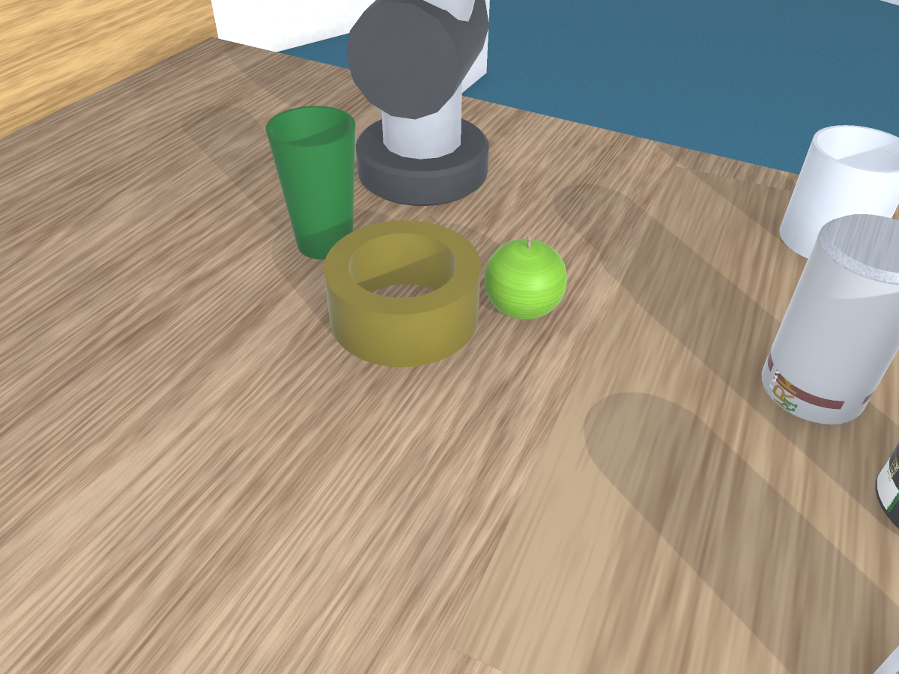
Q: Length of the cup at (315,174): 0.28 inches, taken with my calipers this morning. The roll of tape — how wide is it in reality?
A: 4.1 inches
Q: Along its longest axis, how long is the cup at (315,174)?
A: It looks closer to 4.6 inches, so I'd double-check that 0.28 inches.
